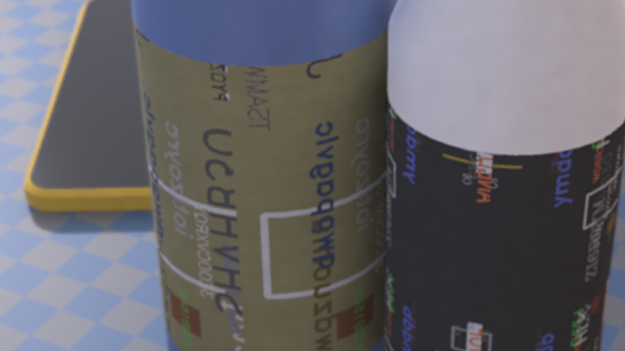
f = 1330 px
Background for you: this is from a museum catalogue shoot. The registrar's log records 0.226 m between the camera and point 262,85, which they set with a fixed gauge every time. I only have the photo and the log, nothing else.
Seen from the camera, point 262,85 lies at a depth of 0.226 m.
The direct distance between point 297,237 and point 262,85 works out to 0.032 m.
